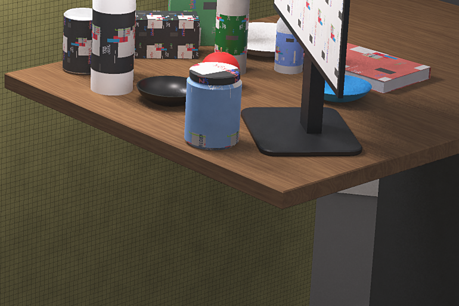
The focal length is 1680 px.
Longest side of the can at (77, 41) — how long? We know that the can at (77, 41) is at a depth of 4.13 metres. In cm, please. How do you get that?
Distance from the camera = 413.0 cm (as stated)
Edges: (76, 74), (78, 8)
Span in pixels = sqrt((78 - 76)^2 + (74 - 8)^2) = 66 px
Physical span = distance from the camera * span in pixels / focal length = 413.0 * 66 / 1680 = 16.2 cm
